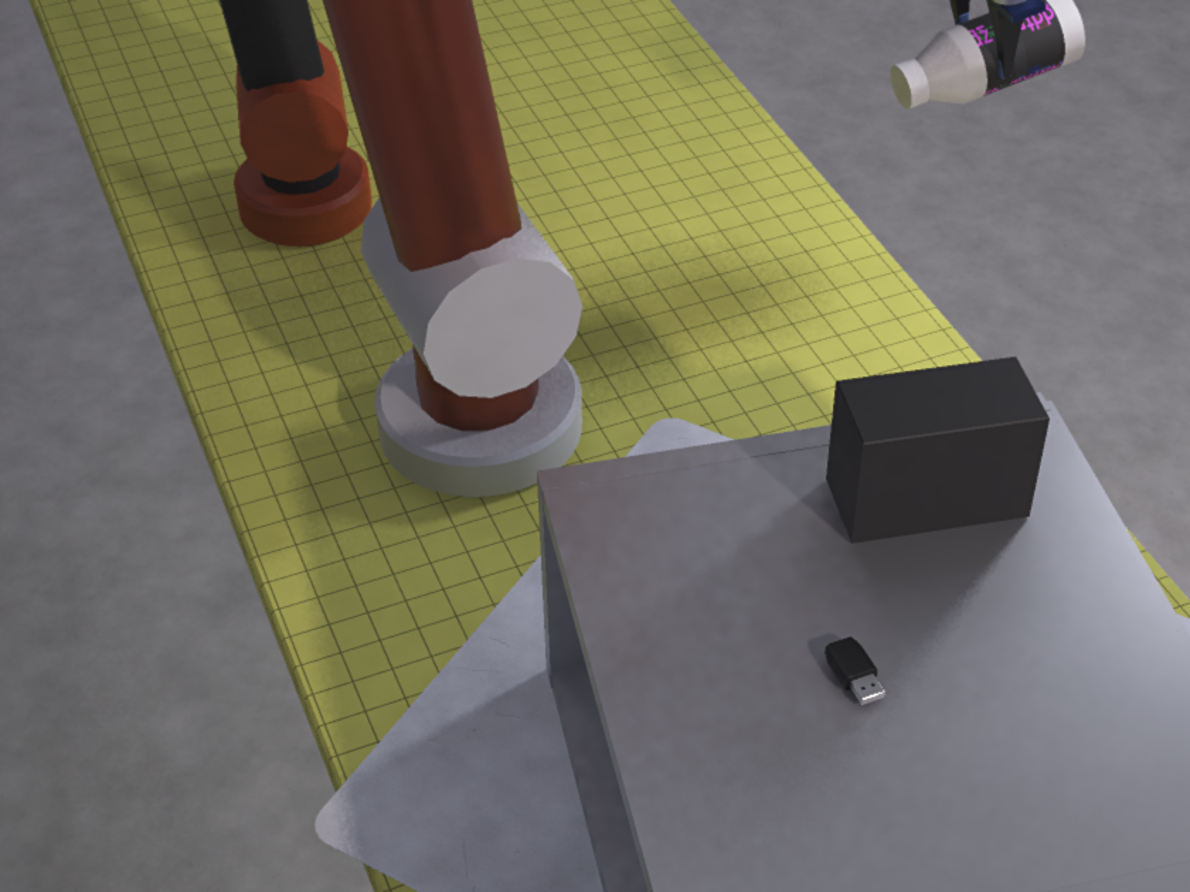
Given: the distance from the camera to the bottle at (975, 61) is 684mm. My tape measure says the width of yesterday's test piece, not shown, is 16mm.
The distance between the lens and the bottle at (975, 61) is 684mm.
